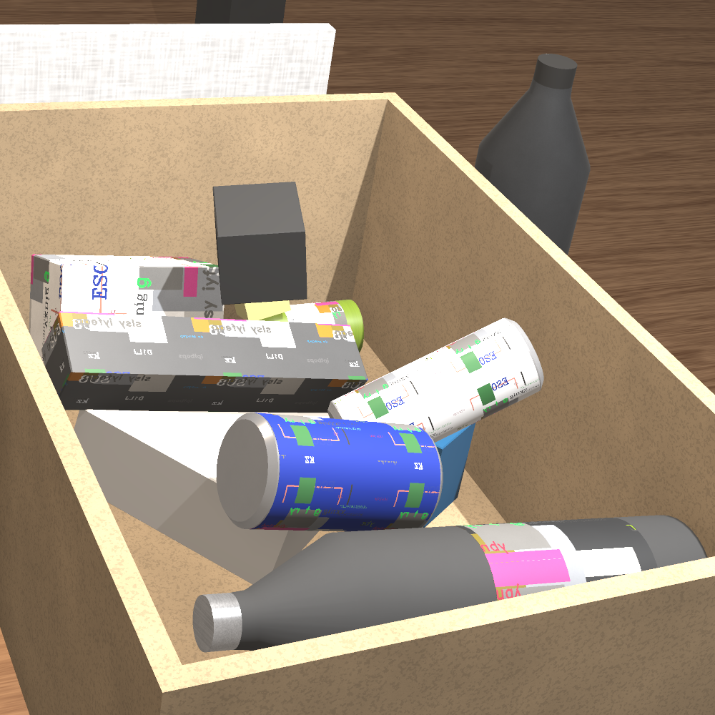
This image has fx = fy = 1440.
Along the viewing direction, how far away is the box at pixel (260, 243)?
About 98.8 cm from the camera.

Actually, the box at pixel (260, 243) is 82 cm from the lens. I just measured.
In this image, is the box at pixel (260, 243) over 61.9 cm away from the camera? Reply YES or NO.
YES

